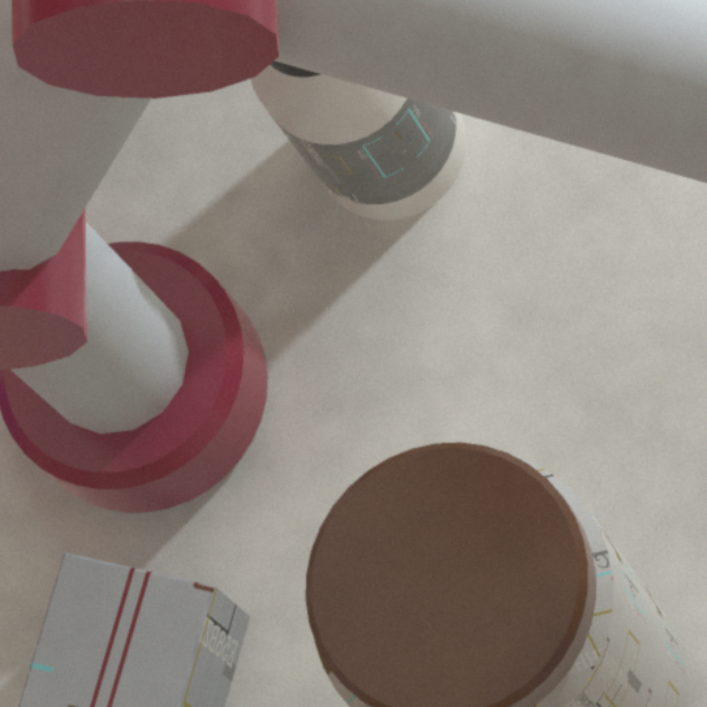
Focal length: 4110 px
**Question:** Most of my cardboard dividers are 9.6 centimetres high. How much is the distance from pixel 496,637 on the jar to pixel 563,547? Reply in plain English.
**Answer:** A string stretched from pixel 496,637 on the jar to pixel 563,547 would measure 2.8 centimetres.

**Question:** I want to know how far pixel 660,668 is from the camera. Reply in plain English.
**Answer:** The distance between the lens and pixel 660,668 is 109.8 centimetres.

